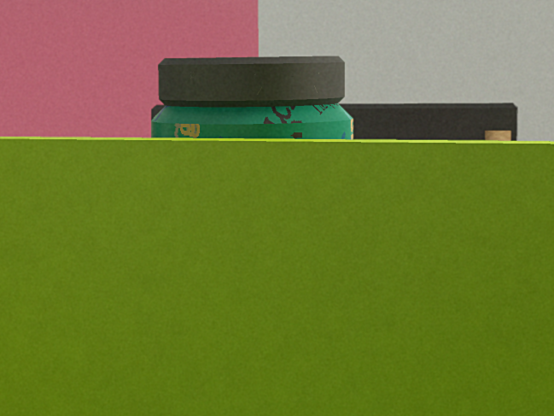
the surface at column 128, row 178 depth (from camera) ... 0.43 meters
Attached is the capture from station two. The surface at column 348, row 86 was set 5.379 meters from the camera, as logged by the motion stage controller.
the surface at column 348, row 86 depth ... 5.379 meters
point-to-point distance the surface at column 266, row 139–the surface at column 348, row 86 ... 4.98 meters
